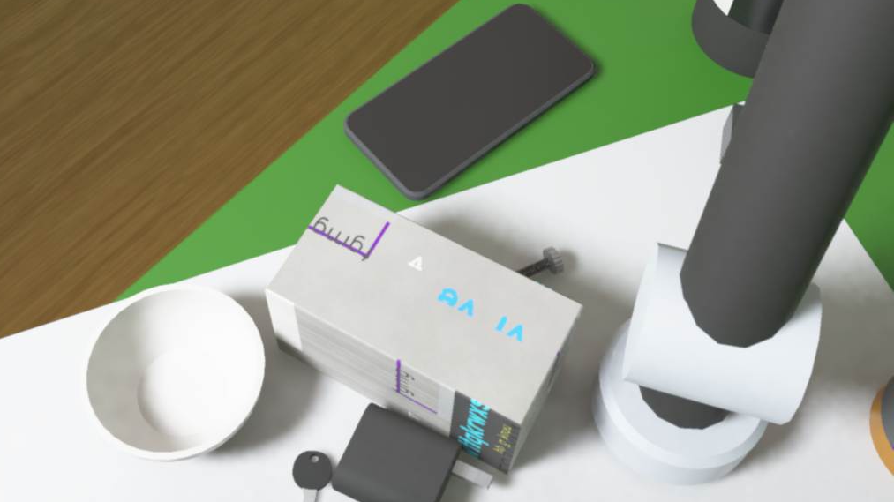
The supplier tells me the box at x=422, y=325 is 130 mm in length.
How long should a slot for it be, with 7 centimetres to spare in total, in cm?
20 centimetres
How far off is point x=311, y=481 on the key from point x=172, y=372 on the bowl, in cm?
Around 8.8 centimetres
